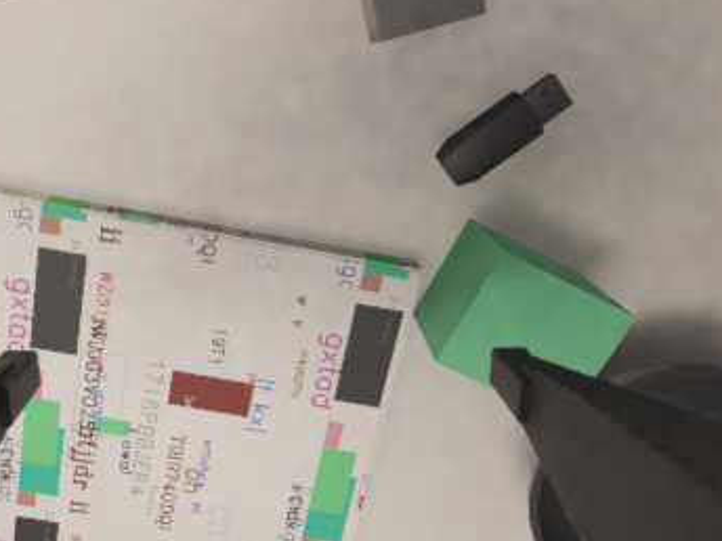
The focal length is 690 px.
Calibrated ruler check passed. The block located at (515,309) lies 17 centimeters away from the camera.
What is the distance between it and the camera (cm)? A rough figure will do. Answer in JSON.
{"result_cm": 17}

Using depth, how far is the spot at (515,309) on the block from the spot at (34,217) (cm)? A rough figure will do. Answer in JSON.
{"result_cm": 13}

